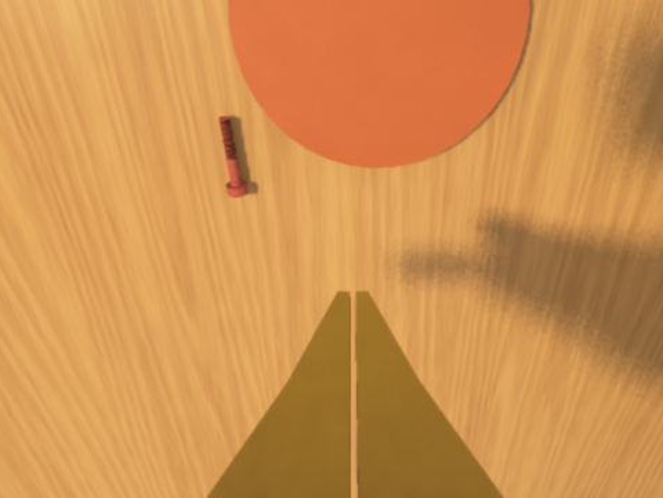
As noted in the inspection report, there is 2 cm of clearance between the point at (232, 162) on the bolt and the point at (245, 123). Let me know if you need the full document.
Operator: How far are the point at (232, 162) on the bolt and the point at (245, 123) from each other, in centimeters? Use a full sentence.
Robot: As the crow flies, the point at (232, 162) on the bolt to the point at (245, 123) is 2 cm.
